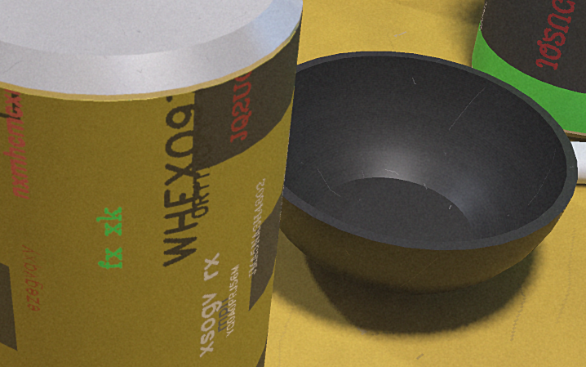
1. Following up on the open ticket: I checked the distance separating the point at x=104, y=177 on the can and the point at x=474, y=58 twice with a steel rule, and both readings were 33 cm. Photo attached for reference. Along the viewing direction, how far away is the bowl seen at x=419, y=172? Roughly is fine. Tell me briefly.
The depth is 43 cm.
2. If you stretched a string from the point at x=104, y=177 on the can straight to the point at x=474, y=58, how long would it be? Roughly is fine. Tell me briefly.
It's 33 cm.
